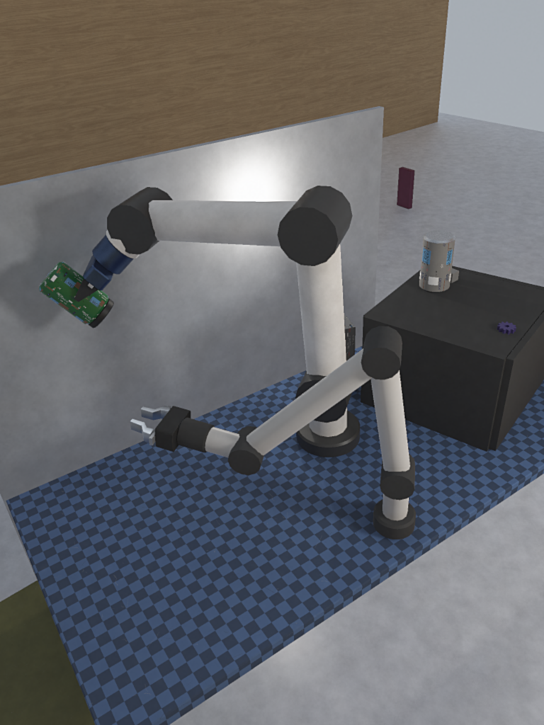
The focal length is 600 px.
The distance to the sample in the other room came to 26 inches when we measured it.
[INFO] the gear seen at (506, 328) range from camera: 46 inches
